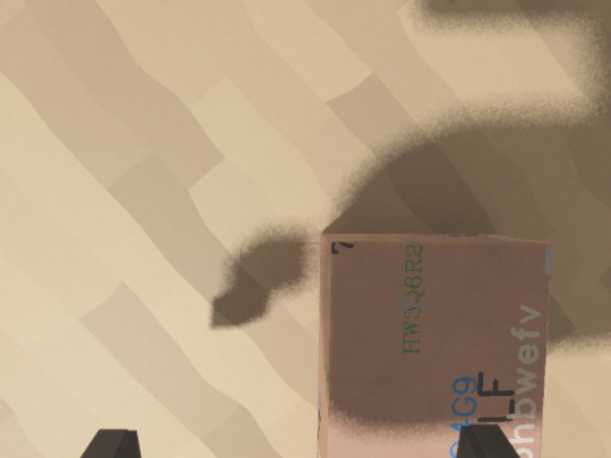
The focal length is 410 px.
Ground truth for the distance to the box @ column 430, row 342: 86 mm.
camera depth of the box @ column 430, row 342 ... 86 mm
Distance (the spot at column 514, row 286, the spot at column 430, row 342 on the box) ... 22 mm
